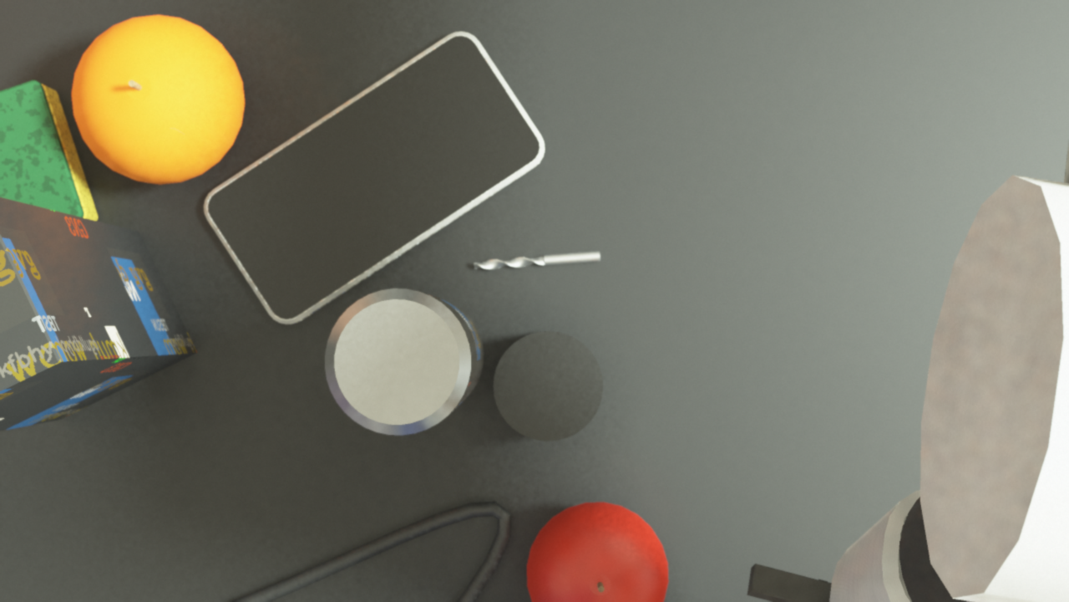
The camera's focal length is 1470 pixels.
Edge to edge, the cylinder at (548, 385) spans 5 cm.
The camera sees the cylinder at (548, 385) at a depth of 62 cm.
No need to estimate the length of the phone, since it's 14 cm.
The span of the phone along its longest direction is 14 cm.
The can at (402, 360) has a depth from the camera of 51 cm.
